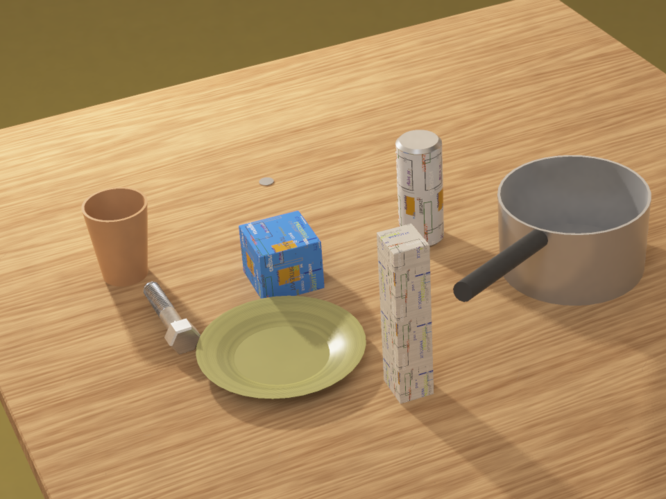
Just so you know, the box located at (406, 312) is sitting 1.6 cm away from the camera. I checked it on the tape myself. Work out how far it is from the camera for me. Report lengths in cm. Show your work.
1.6 cm can't be right, so I'll go by the picture.
True size: about 5.2 cm
Edge pixels: (381, 315), (431, 312)
Apparent size = sqrt((431 - 381)^2 + (315 - 312)^2) = 50 px
Focal length: about 1570 px
Distance from the camera = focal length * true size / apparent size = 1570 * 5.2 / 50 = 163.3 cm
